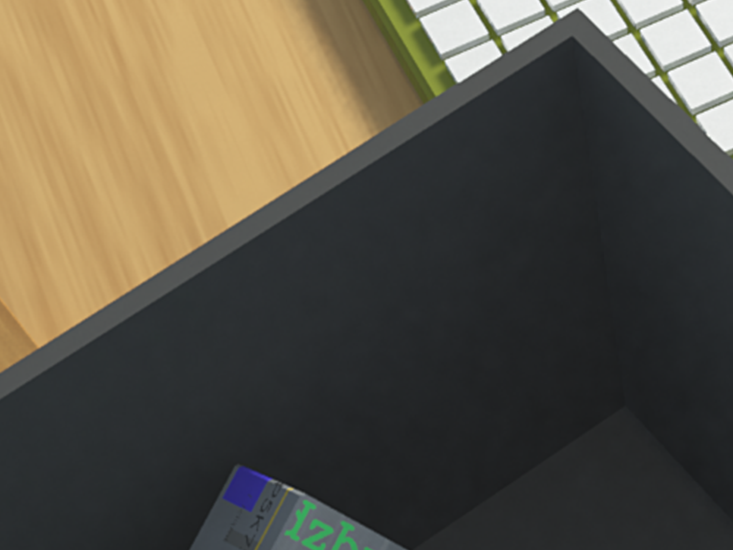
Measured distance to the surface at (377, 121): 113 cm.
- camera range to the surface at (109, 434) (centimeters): 89
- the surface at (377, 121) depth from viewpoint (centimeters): 113
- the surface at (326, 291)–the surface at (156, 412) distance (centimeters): 6
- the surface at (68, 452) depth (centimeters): 88
